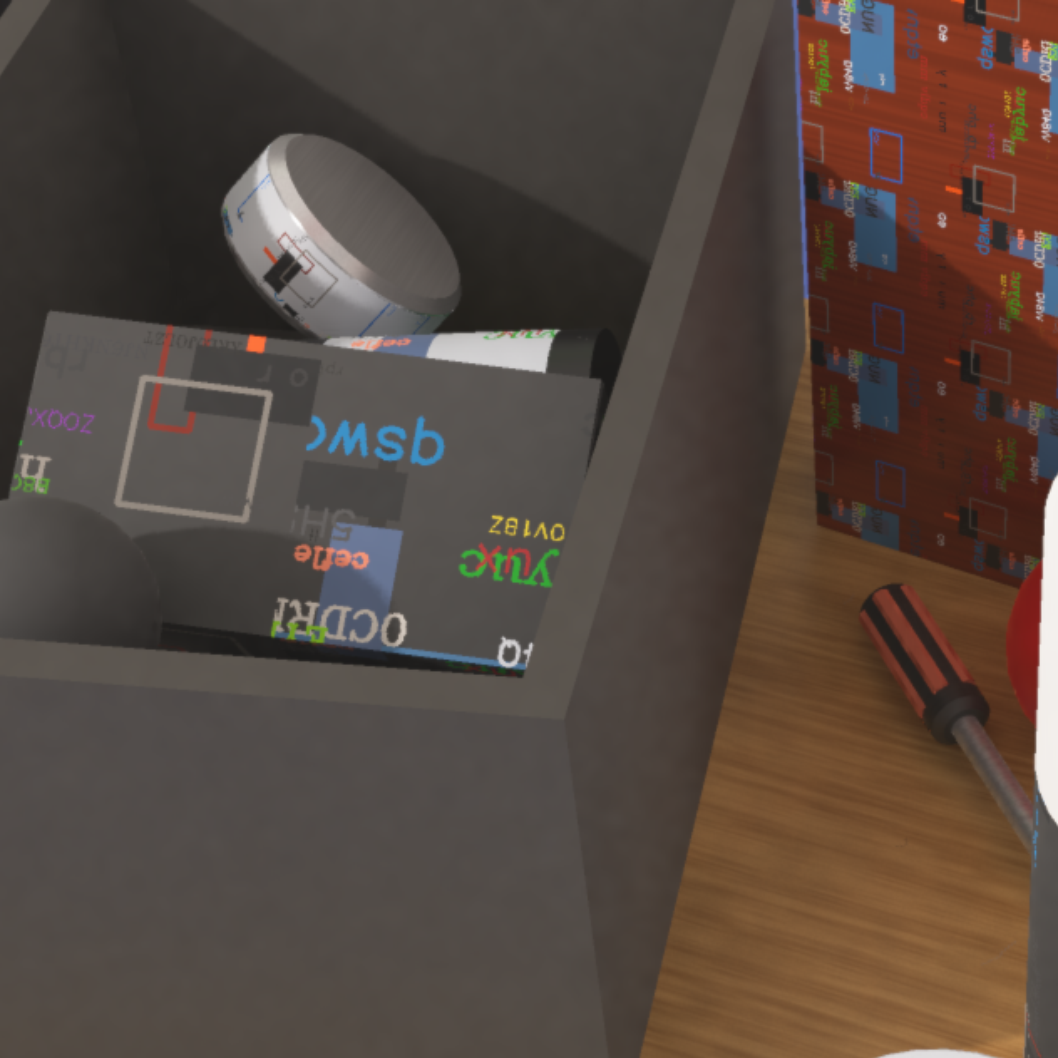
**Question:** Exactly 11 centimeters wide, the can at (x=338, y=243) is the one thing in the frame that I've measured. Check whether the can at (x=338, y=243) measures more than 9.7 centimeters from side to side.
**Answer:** yep

